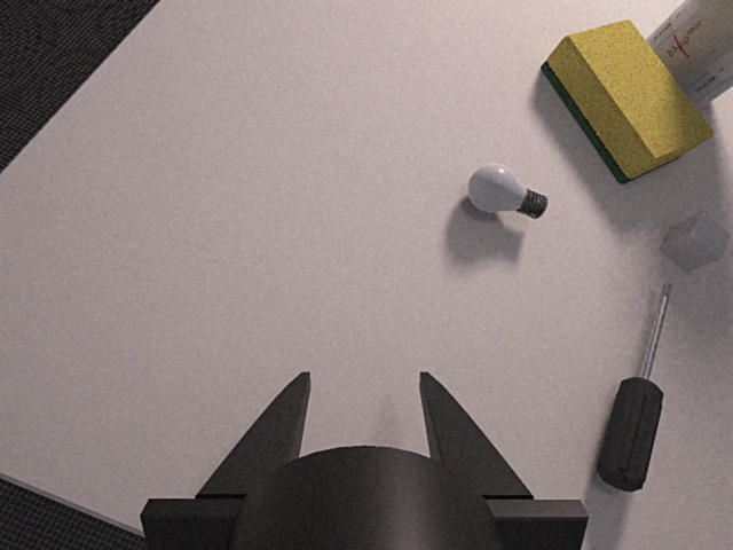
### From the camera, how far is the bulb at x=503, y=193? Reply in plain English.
I'd say 9 in.

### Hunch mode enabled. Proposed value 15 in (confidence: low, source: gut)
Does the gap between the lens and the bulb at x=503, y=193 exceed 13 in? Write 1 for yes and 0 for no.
0

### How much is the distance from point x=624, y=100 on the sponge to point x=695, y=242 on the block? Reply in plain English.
Straight line: 4 in.

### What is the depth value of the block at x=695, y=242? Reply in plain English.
It's roughly 10 in from the lens.

